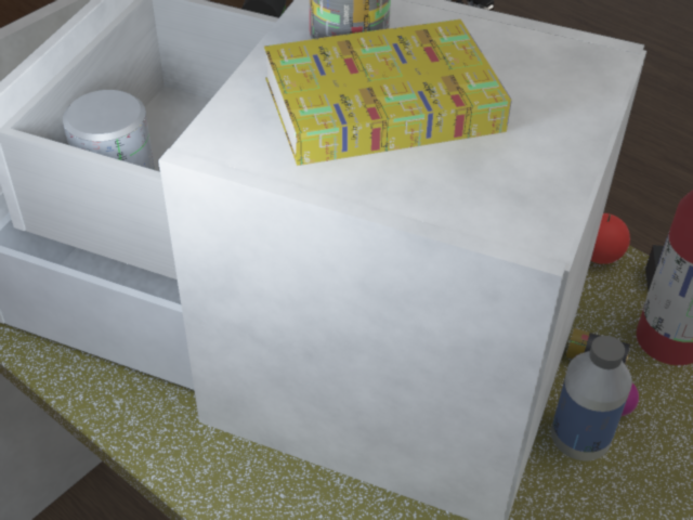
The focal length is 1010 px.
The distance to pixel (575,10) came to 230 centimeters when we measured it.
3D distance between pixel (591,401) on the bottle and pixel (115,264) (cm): 42
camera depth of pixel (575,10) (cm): 230
